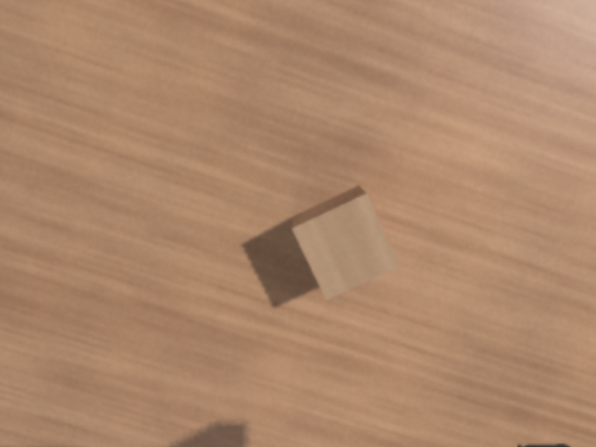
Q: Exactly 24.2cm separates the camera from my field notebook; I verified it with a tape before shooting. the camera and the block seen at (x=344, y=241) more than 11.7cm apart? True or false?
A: True.
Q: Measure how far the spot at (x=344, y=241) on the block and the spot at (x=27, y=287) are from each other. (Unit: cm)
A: 9.6
